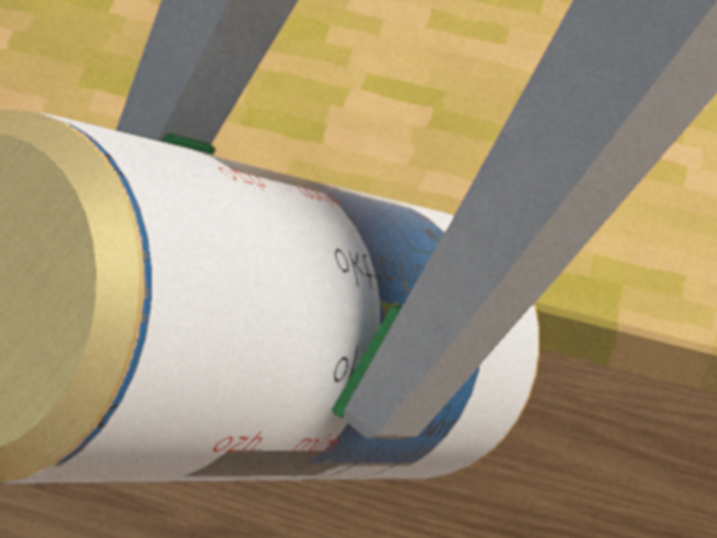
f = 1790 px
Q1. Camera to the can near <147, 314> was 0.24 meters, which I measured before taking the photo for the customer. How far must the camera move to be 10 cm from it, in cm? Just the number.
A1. 14

